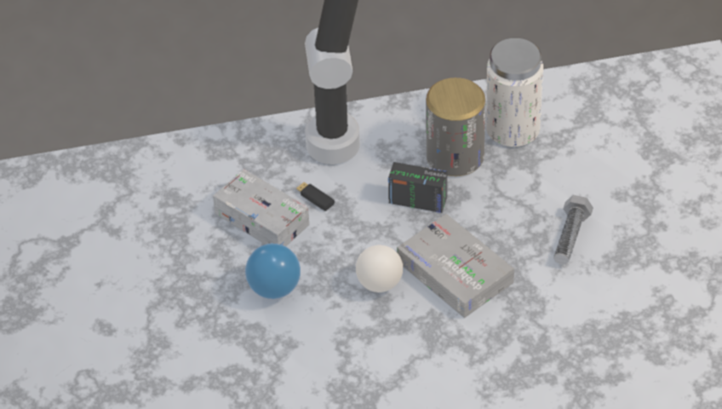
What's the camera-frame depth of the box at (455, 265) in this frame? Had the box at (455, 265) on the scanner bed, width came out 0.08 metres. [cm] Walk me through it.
Real size ~ 8.0 cm (your figure)
Edges: (433, 291), (477, 238)
Apparent size = sqrt((477 - 433)**2 + (291 - 238)**2) = 69 px
Focal length ~ 2200 px
Distance = focal length * real size / apparent size = 2200 * 8.0 / 69 = 255.1 cm
